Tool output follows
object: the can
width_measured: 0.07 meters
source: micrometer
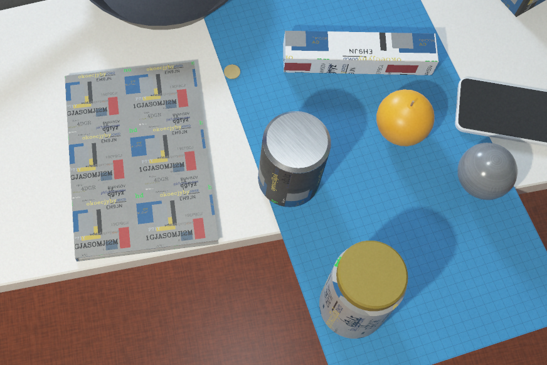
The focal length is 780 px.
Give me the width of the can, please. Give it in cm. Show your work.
Actual size = 7.0 cm (given)
So the width is 7.0 cm.
